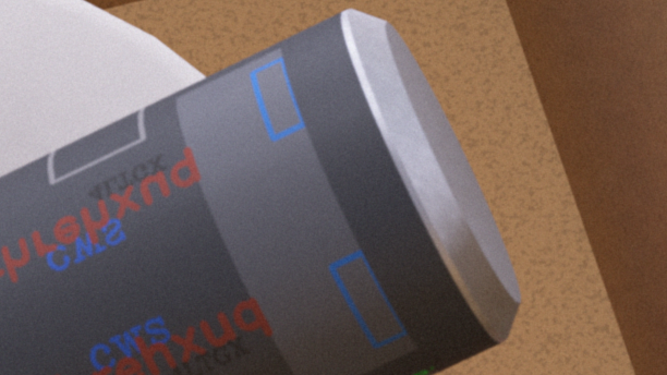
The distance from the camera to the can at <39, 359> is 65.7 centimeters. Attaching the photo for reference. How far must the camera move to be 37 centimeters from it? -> Going by the figure you gave, it's 28.7 centimeters.
